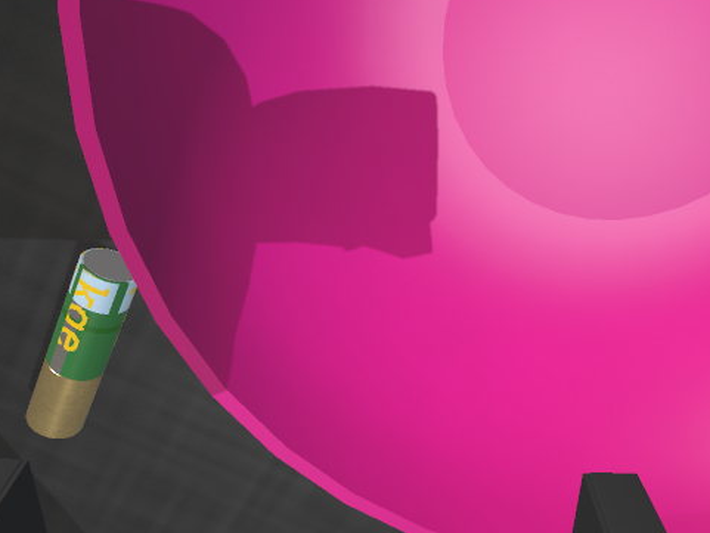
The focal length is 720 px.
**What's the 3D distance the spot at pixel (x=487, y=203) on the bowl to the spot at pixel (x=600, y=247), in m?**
0.029

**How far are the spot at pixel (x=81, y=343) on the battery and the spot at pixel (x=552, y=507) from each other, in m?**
0.113

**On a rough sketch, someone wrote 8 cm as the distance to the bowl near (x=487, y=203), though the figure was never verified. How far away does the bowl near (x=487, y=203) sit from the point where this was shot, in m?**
0.162

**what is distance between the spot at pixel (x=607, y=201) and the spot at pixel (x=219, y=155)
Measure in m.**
0.087

